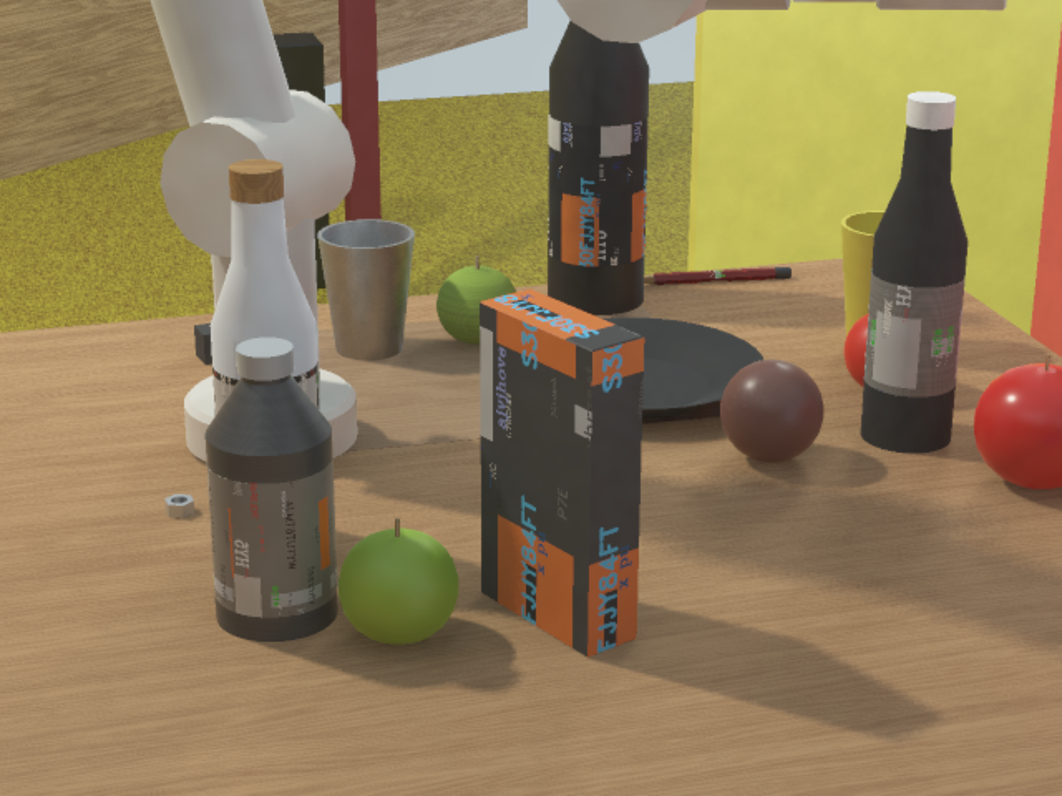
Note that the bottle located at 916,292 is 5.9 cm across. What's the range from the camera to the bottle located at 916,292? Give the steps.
Physical span = 5.9 cm (your figure)
Endpoints: (871, 269), (964, 275)
Span in pixels = √((964 - 871)² + (275 - 269)²) = 93 px
Focal length ≈ 2070 px
Depth = focal length × physical span / span in pixels = 2070 × 5.9 / 93 = 131.3 cm
